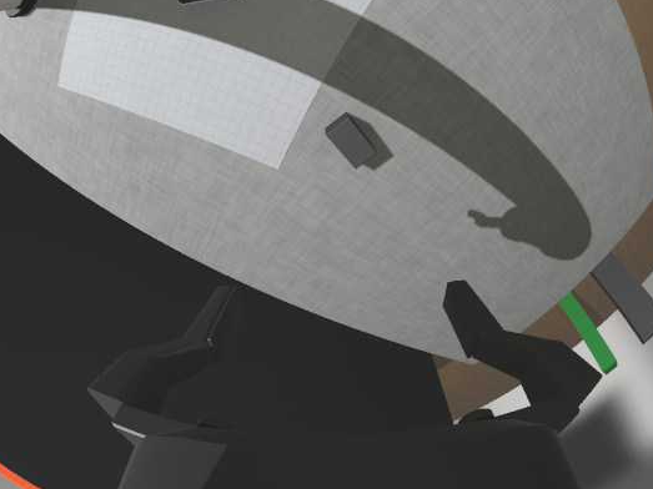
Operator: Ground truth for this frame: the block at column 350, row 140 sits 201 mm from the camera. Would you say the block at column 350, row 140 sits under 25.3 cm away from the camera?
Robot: Yes
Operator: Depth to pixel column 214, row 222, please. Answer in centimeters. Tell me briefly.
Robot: It's 26.7 cm away.
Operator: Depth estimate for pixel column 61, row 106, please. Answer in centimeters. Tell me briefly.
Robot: 17.1 cm from the camera.
